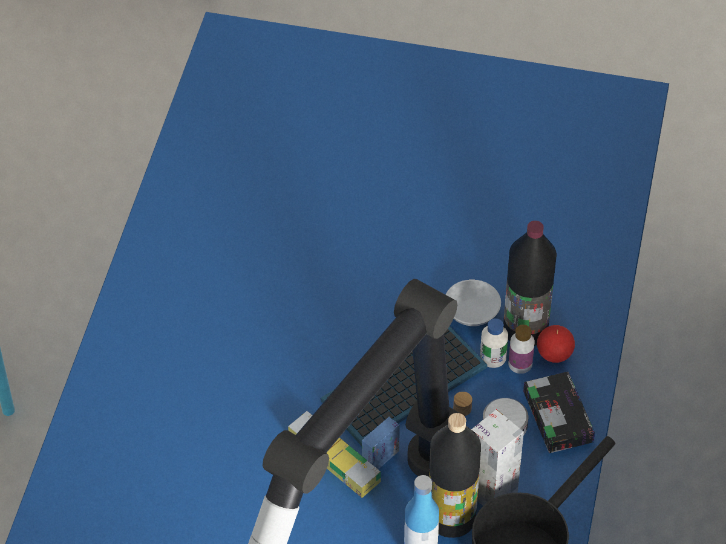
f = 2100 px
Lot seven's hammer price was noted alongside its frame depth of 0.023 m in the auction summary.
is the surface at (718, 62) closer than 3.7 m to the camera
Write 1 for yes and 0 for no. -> 0
